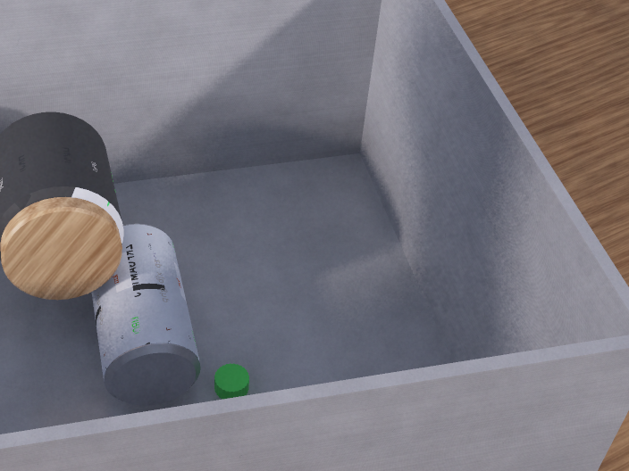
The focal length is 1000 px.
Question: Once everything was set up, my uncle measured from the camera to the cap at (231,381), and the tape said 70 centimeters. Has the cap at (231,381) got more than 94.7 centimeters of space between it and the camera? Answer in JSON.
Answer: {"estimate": false}

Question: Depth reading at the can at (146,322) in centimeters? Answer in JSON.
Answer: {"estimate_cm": 66.2}

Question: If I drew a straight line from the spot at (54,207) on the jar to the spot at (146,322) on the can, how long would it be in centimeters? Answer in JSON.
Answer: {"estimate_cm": 9.8}

